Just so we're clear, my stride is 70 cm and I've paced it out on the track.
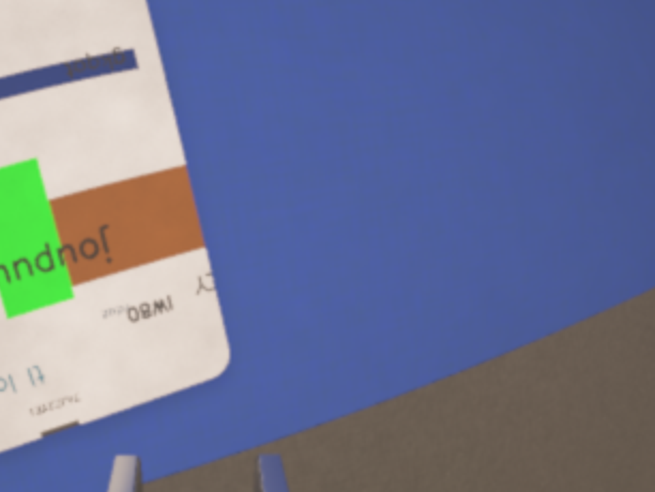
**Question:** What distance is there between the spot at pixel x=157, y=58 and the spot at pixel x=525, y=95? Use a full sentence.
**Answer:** Measured in 3D, the distance from the spot at pixel x=157, y=58 to the spot at pixel x=525, y=95 is 24.3 cm.

